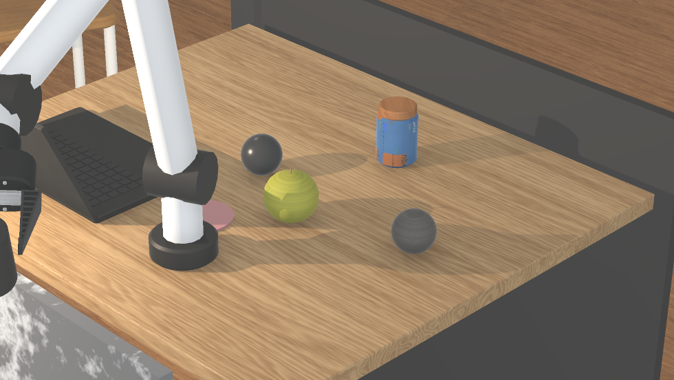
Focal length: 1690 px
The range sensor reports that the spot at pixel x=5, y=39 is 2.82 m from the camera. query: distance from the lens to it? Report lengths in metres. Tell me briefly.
The range from the camera to the spot at pixel x=5, y=39 is 2.82 m.
